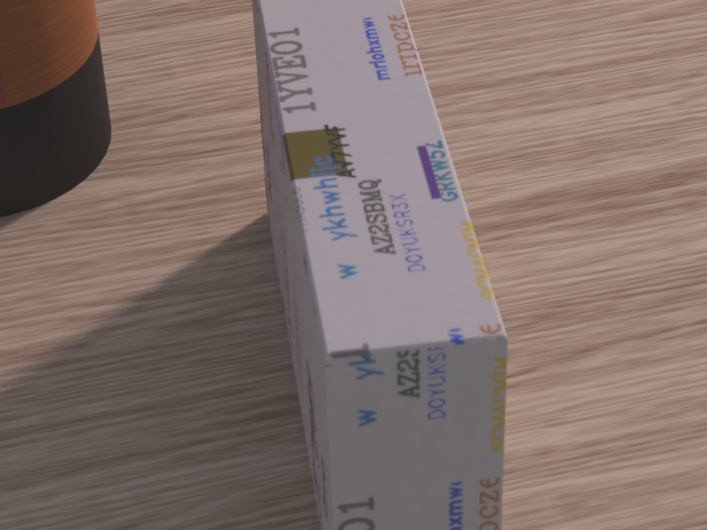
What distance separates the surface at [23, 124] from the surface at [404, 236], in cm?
18.9 cm.
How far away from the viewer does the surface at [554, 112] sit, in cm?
61.8 cm.
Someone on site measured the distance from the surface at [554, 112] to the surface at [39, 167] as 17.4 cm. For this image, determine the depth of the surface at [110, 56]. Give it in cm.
65.2 cm.
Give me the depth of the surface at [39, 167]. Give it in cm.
57.5 cm.
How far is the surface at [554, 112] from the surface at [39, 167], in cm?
17.4 cm.
